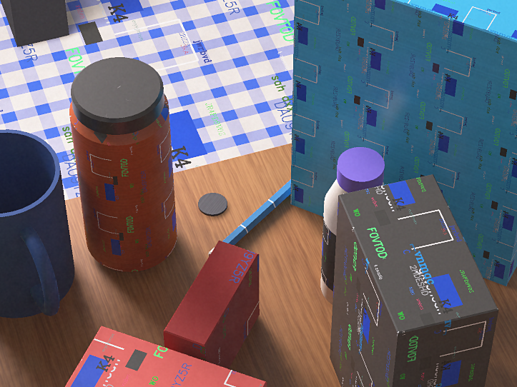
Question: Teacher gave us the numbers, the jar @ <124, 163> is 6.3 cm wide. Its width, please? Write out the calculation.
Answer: Real size ≈ 6.3 cm (from the question)
There's nothing to calculate: the width is 6.3 cm.
